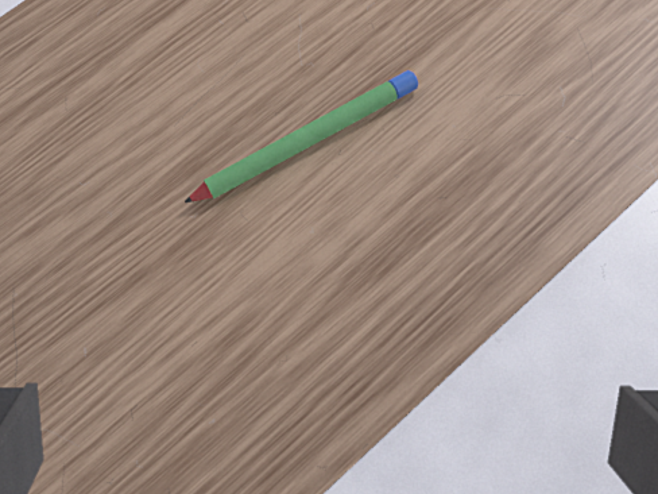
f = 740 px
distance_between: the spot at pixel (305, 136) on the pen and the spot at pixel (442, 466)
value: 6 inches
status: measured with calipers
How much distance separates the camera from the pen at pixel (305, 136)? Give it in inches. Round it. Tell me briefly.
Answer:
That's 13 inches.
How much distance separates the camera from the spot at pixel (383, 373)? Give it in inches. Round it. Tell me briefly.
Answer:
11 inches from the camera.
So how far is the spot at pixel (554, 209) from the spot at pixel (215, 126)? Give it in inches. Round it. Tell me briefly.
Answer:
Straight line: 6 inches.
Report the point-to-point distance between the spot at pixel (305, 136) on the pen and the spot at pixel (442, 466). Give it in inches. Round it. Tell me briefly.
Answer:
6 inches
